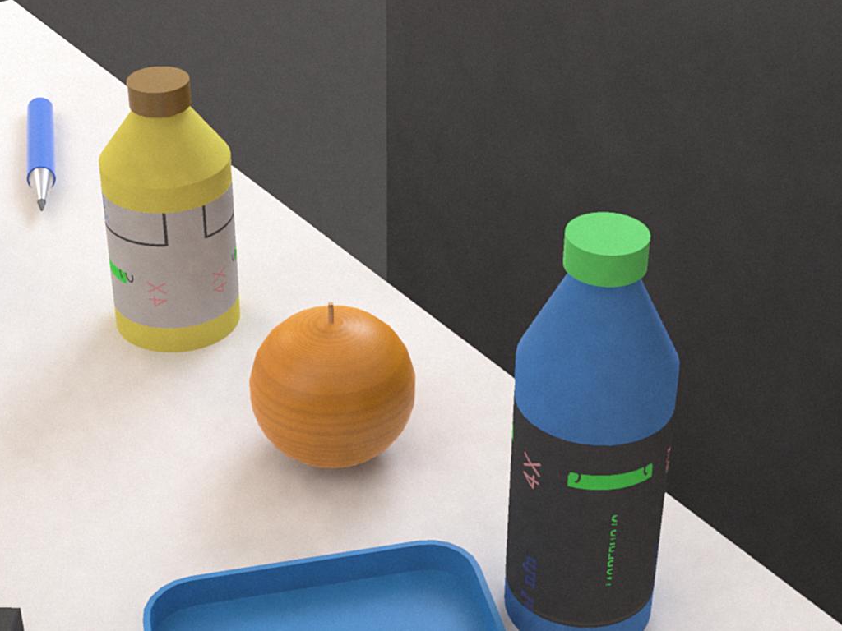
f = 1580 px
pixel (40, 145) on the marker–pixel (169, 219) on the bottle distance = 0.231 m.
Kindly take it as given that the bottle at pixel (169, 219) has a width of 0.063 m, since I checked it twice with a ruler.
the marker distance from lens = 0.962 m.
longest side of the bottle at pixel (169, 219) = 0.145 m.
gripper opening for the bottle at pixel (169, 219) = 0.063 m.
